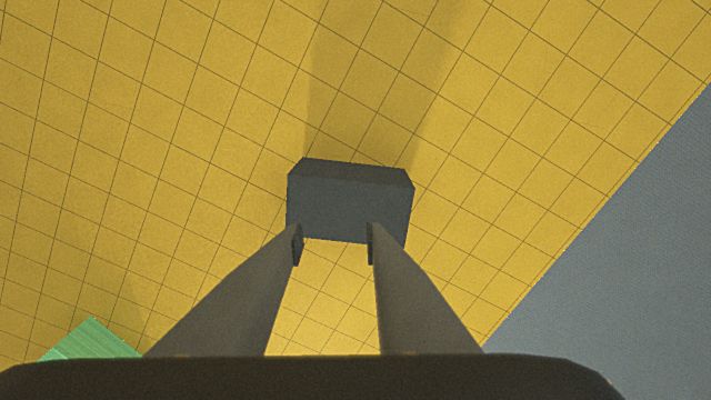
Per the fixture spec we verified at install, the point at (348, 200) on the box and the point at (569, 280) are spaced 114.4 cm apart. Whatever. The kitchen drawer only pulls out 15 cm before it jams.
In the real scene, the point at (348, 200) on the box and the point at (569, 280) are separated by 114.4 cm, point to point.
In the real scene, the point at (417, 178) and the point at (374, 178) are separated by 6.6 cm, point to point.
